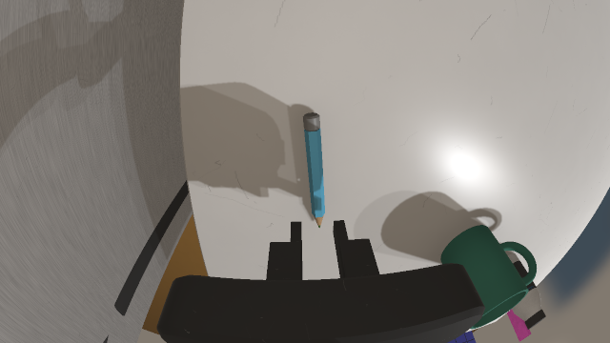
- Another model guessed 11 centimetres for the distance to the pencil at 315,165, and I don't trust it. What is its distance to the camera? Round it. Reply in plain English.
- Along the camera's viewing axis, the pencil at 315,165 is 14 centimetres out.
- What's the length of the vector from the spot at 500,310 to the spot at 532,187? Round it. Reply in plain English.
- The direct distance between the spot at 500,310 and the spot at 532,187 works out to 13 centimetres.
